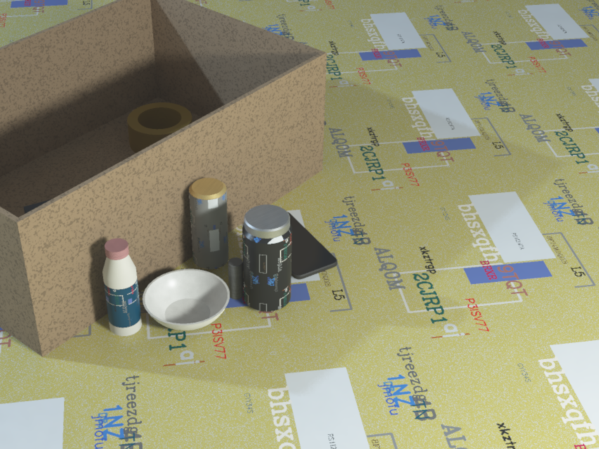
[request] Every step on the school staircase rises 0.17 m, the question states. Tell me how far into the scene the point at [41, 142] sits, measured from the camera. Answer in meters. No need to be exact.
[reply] 1.7
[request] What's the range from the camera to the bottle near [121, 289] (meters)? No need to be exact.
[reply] 1.3
